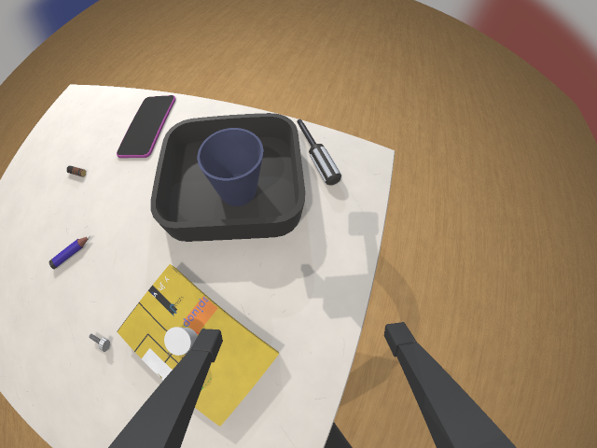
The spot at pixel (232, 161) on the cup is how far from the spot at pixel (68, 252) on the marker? Roughly 299 millimetres.
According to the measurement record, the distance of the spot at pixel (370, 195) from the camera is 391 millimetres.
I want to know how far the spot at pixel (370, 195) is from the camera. You said it's 391 millimetres.
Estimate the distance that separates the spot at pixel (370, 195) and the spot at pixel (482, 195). Straight line: 1351 millimetres.
